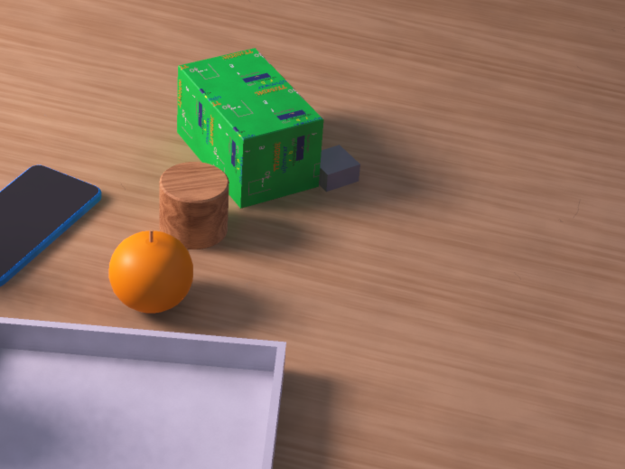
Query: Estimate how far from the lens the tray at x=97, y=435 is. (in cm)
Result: 108.8 cm
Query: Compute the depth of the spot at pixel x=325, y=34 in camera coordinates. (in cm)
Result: 152.3 cm
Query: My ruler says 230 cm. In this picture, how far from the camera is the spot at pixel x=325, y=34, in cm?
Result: 230 cm
